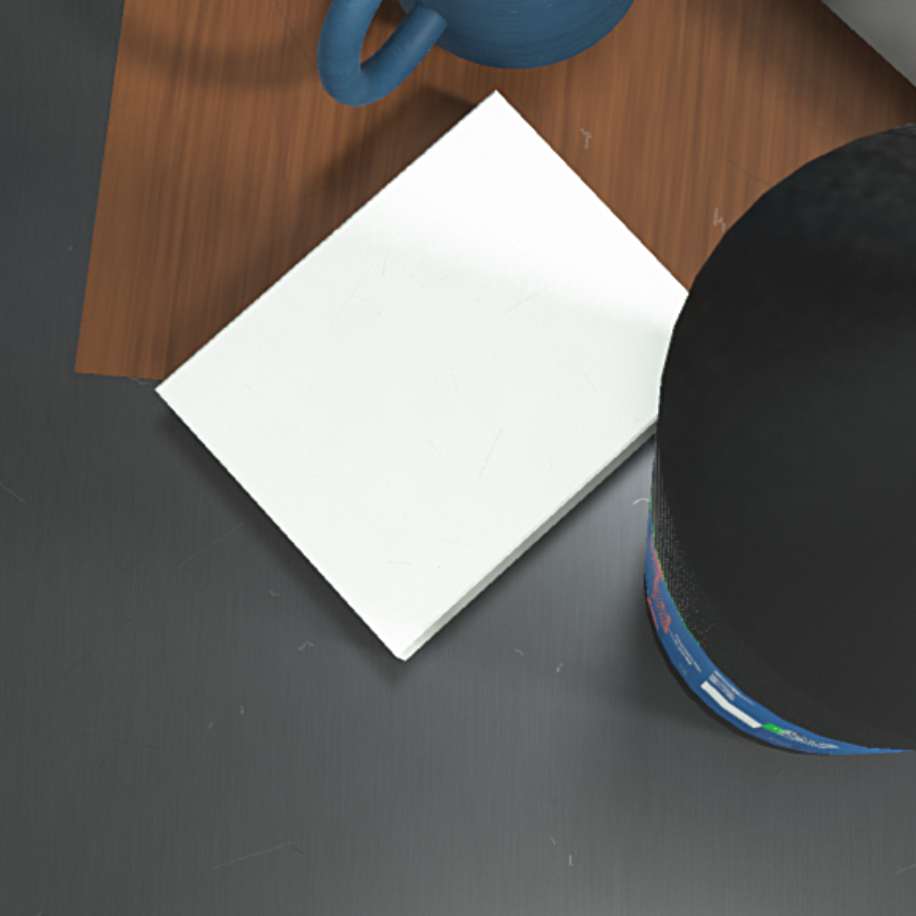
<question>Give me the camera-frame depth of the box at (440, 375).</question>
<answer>Looks like 49.2 cm.</answer>
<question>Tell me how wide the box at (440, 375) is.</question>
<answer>About 11.3 cm.</answer>
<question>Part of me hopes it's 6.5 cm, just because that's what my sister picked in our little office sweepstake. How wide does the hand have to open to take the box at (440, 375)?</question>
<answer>About 11.3 cm.</answer>
